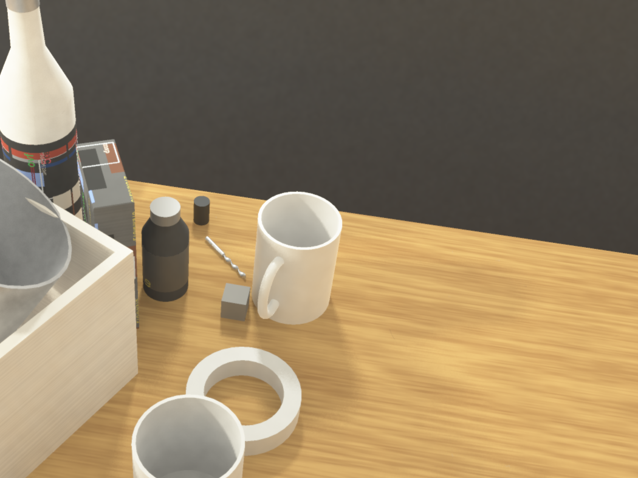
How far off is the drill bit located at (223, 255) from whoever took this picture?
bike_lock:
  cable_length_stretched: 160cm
105.4cm
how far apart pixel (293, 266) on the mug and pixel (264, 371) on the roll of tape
10.7cm
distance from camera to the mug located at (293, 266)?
93.6cm
